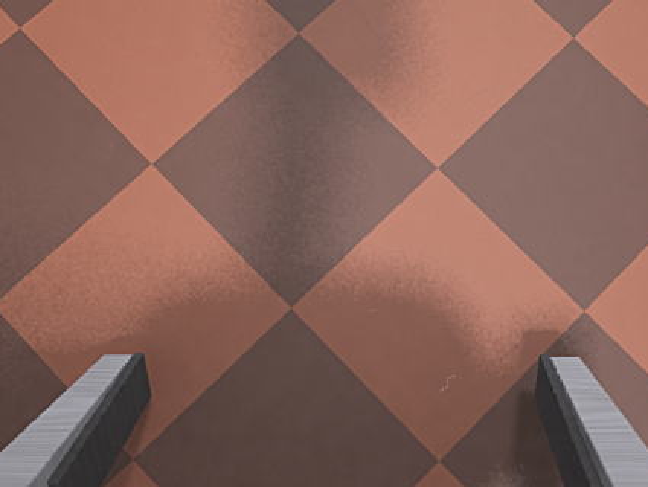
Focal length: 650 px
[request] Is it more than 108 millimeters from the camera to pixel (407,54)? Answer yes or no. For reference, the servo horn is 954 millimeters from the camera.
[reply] Yes.
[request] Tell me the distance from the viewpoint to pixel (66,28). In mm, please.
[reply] Roughly 155 millimeters.
